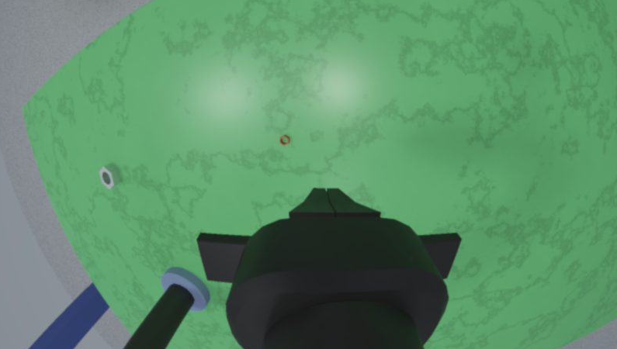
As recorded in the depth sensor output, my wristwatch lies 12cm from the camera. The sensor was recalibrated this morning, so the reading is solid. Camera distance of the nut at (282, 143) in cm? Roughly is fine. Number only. 27
